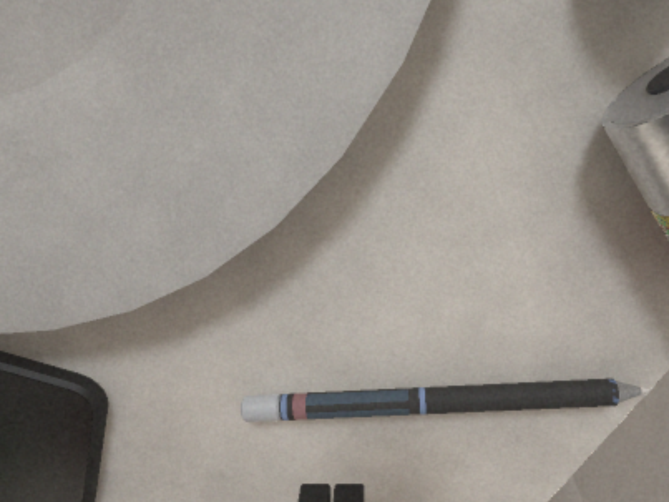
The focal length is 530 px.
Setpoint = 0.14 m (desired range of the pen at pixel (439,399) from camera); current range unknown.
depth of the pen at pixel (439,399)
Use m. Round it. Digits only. 0.16
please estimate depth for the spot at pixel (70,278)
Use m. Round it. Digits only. 0.14
